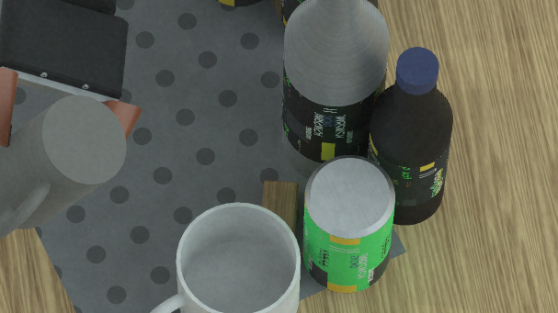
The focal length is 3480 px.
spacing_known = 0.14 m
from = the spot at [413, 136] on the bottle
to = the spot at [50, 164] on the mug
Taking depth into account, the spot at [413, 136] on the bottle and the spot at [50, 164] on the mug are 0.14 m apart.
